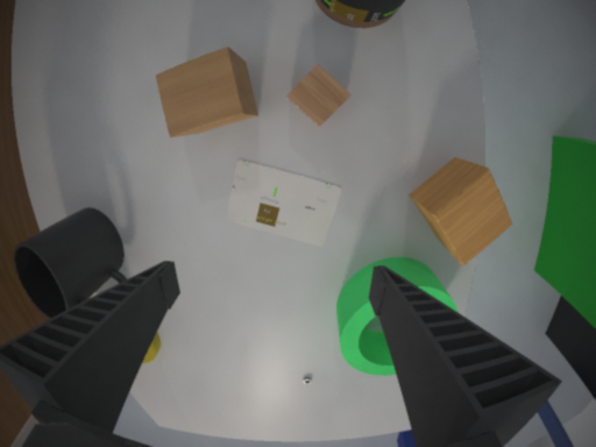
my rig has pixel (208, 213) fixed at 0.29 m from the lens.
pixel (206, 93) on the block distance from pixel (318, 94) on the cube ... 0.09 m
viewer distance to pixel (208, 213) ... 0.29 m
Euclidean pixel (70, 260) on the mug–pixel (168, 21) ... 0.275 m
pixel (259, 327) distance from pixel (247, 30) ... 0.351 m
